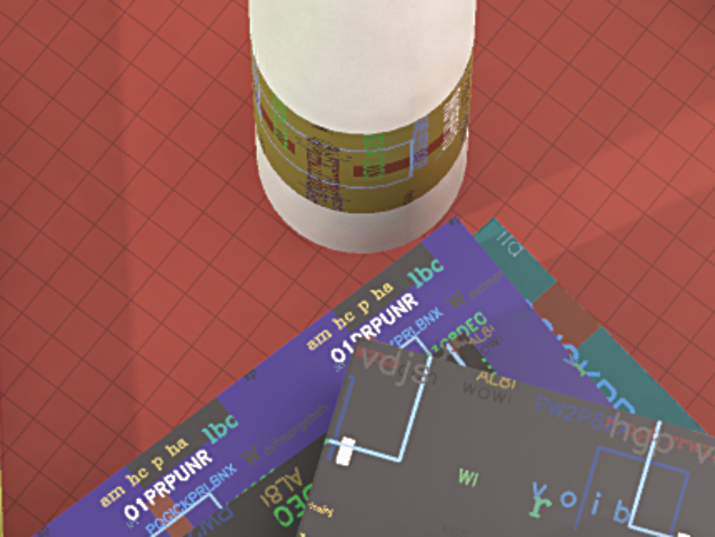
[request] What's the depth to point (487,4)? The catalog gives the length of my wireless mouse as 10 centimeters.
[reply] 179 centimeters.
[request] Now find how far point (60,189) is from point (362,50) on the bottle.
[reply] 18 centimeters.
